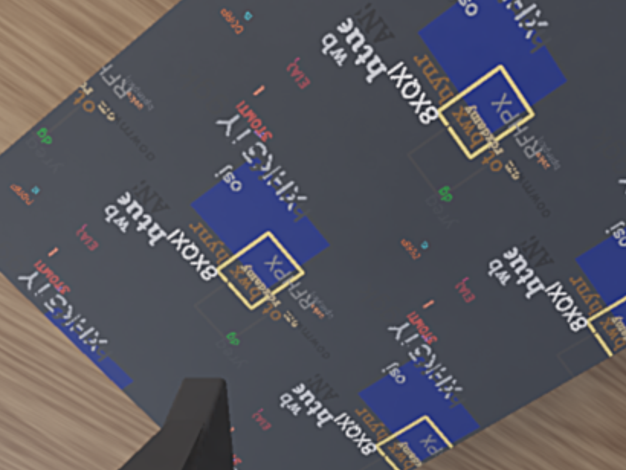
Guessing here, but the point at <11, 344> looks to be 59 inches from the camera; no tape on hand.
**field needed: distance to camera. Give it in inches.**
9.5

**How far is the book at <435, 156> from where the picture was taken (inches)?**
6.8

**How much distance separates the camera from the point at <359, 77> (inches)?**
6.5

